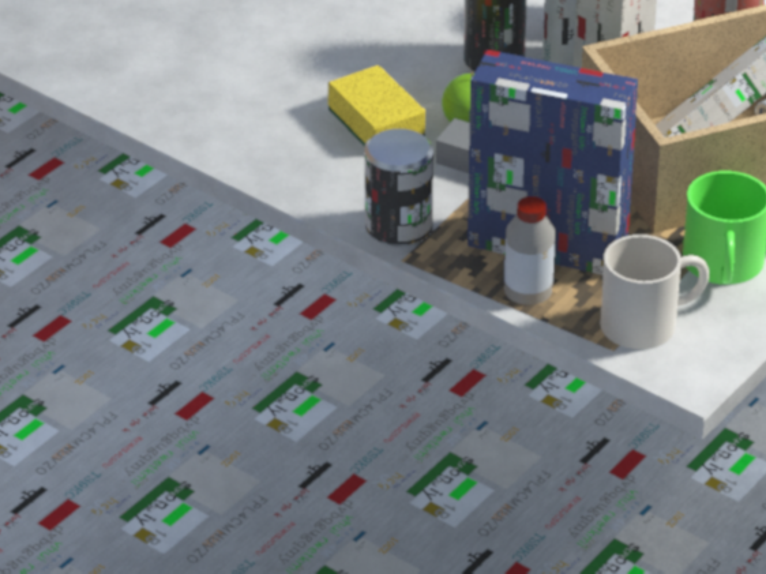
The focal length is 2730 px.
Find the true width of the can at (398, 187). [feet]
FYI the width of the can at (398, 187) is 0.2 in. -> It looks closer to 0.2 ft, so I'd double-check that 0.2 in.
